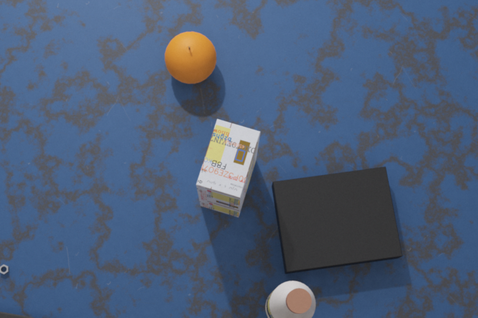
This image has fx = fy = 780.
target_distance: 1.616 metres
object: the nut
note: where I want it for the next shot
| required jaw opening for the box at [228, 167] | 0.066 metres |
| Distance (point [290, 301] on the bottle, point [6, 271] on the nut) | 0.468 metres |
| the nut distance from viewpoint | 1.163 metres |
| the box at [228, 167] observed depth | 1.028 metres |
